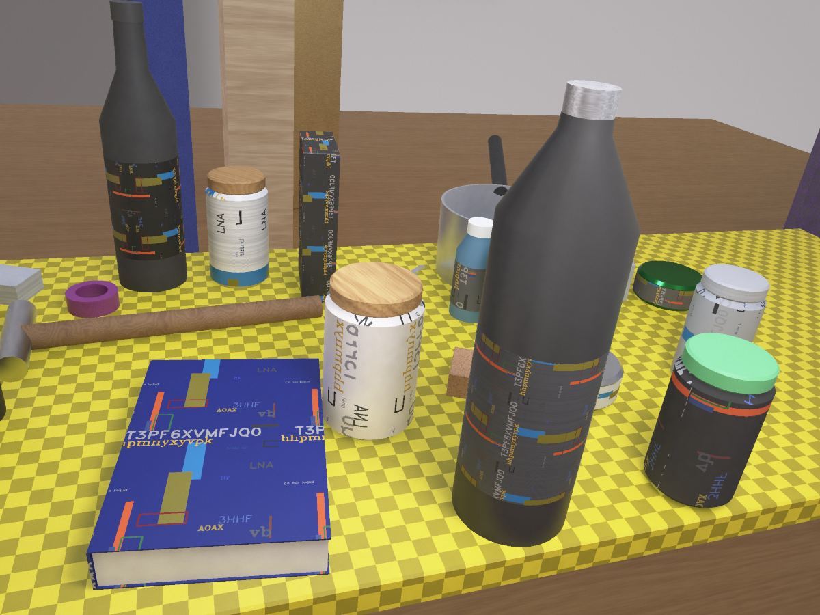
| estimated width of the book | 14.6 cm |
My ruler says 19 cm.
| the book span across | 19 cm |
